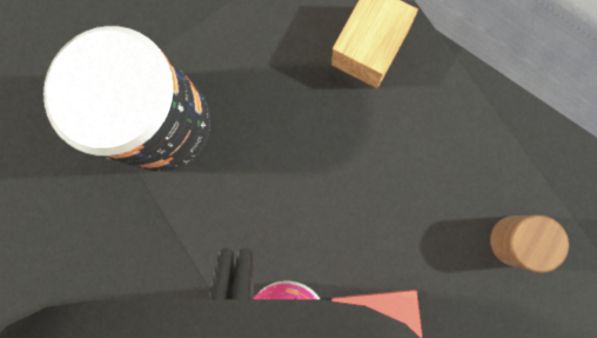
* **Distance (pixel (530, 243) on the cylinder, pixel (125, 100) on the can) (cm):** 26
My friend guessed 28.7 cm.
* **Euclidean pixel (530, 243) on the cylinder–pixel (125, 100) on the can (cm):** 26
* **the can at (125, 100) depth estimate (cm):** 29.9
